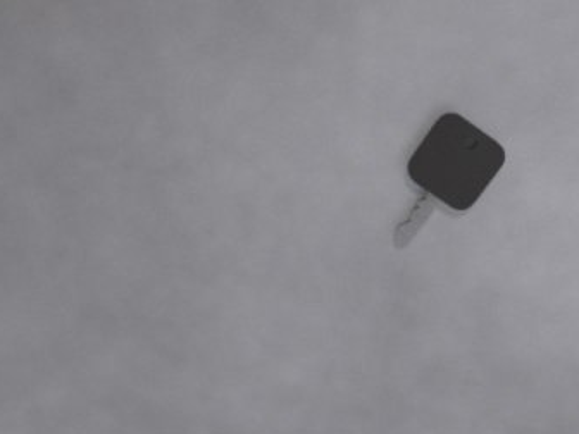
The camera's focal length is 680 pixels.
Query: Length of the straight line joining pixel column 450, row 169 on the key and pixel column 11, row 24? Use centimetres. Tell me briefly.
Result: Around 15.5 cm, point to point.
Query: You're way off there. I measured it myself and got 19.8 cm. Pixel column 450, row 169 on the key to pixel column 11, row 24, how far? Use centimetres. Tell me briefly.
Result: The answer is 19.8 cm.
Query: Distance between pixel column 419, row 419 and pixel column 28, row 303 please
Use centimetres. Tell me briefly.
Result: 20.3 cm
